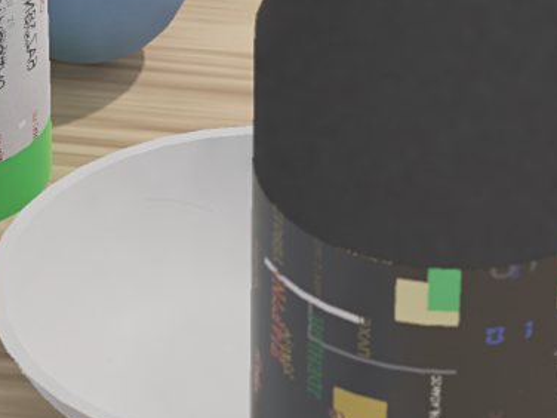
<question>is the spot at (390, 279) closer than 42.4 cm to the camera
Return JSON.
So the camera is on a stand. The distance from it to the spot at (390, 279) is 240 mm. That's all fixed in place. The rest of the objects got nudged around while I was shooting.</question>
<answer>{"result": true}</answer>
